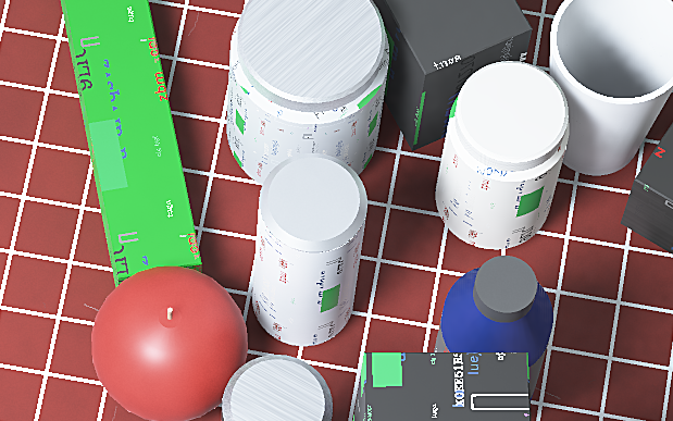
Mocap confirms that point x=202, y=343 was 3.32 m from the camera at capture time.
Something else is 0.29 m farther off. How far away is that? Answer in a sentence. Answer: That comes to 3.61 m.
